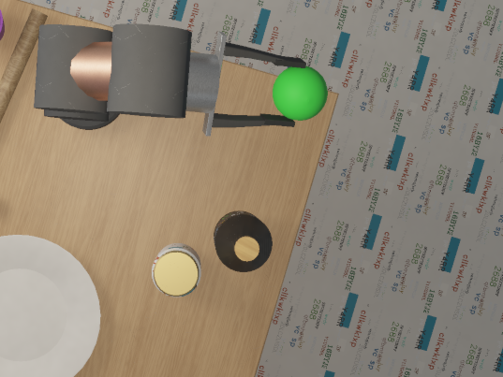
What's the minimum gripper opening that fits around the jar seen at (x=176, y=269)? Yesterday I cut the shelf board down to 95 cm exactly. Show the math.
Distance ≈ 169.3 cm
Edges: (152, 270), (200, 270)
Size in pixels = 200 - 152 = 48 px
Focal length ≈ 1250 px
True size = distance · size in pixels / focal length = 169.3 · 48 / 1250 = 6.5 cm
